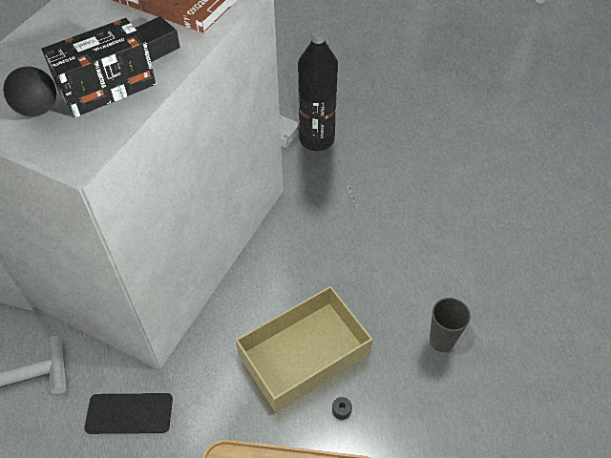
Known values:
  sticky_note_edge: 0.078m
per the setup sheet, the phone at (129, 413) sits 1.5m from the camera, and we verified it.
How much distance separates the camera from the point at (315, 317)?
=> 1.655m
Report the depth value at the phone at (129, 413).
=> 1.5m
